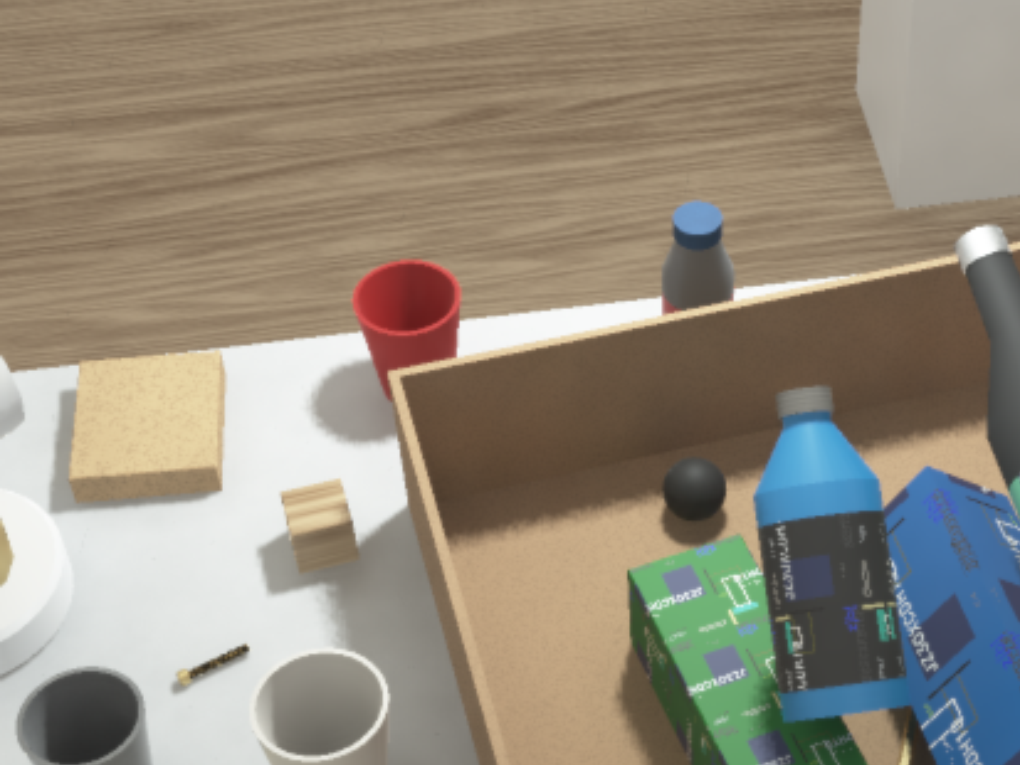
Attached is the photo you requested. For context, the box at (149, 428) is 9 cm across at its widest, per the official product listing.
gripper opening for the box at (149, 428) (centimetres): 9
